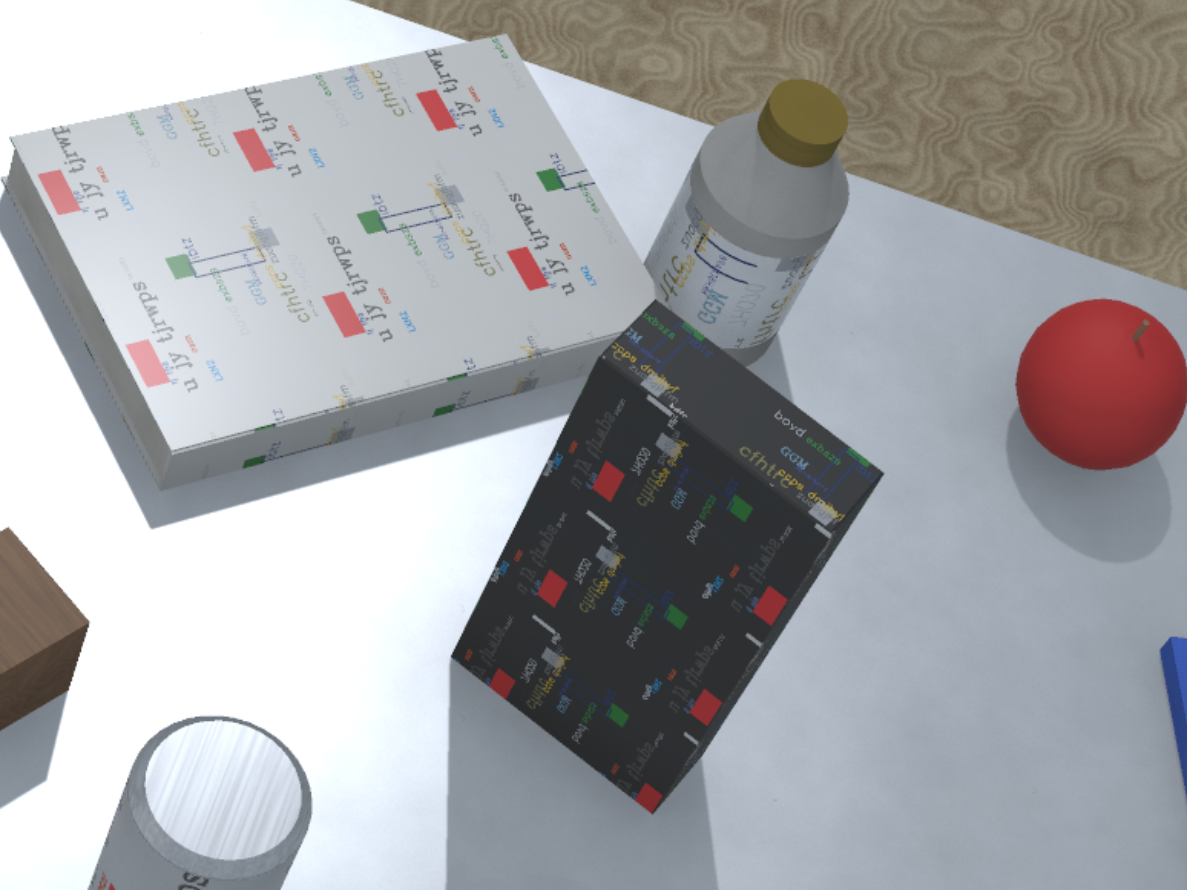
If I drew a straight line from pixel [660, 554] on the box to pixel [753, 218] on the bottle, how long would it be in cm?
approximately 18.7 centimetres

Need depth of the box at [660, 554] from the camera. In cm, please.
approximately 103.5 centimetres

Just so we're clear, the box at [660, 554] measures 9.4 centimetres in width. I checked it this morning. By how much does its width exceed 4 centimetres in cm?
5.4 centimetres

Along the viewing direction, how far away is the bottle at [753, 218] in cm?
approximately 117.5 centimetres

